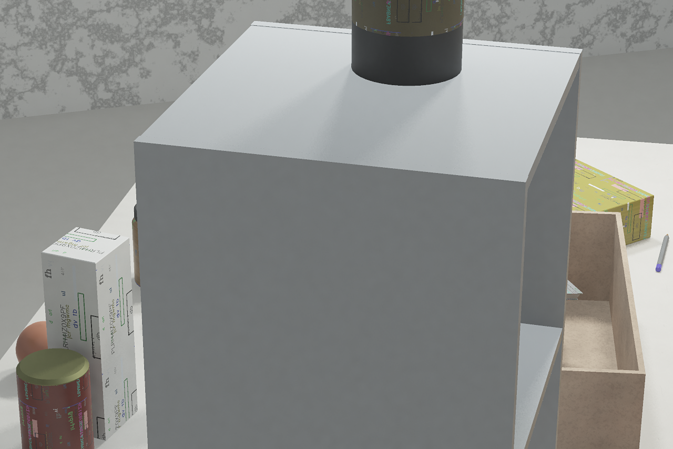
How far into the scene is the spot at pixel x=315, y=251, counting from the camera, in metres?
1.25
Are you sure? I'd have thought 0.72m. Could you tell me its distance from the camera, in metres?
1.25
